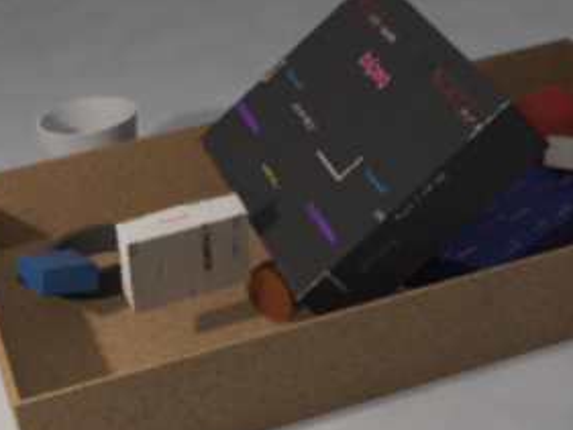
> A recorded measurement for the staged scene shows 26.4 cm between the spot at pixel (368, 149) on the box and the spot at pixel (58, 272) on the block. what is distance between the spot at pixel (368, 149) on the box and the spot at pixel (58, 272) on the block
26.4 cm
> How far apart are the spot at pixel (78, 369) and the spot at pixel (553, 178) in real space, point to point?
42.2 cm
